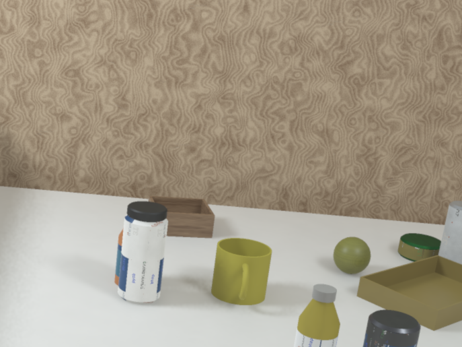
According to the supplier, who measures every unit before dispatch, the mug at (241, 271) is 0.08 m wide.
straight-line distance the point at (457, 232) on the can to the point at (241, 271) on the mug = 0.434 m
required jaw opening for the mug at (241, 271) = 0.08 m
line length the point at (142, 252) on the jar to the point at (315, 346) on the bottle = 0.315 m
